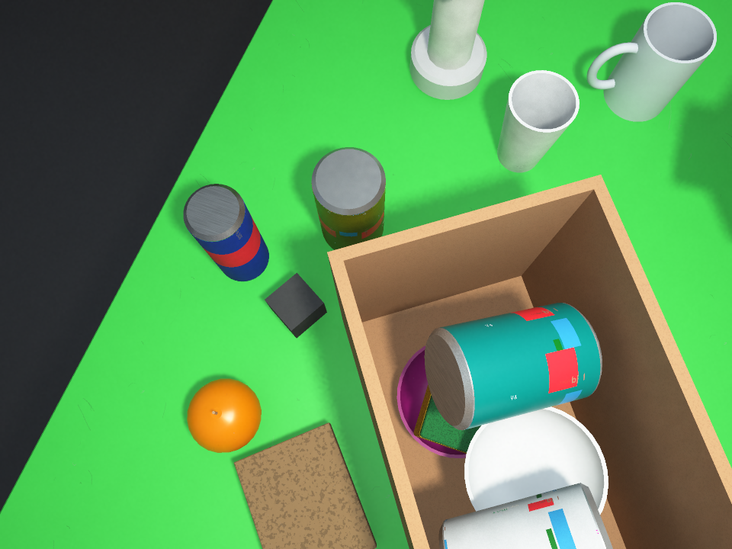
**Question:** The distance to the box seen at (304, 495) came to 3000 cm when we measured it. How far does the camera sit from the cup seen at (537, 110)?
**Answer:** Approximately 63.2 cm

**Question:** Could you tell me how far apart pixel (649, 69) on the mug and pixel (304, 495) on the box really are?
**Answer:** Approximately 53 cm

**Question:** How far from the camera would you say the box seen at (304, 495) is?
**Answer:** It looks closer to 55.2 cm, so I'd double-check that 3000 cm.

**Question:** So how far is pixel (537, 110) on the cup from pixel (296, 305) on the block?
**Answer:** Approximately 32 cm

